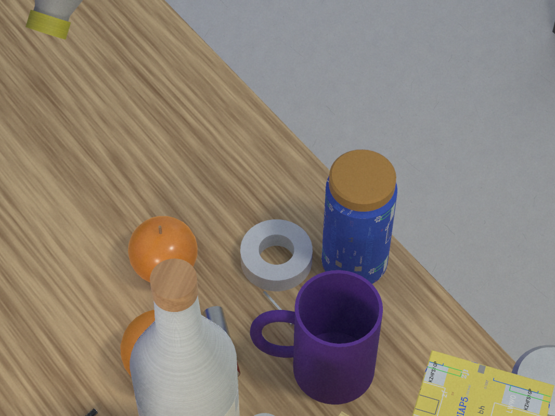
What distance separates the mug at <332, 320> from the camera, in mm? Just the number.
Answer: 1153
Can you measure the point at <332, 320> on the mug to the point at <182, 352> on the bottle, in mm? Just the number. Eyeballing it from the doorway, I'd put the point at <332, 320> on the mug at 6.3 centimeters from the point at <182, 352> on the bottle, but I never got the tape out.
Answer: 274
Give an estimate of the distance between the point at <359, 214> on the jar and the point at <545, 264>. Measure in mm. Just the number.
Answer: 1018
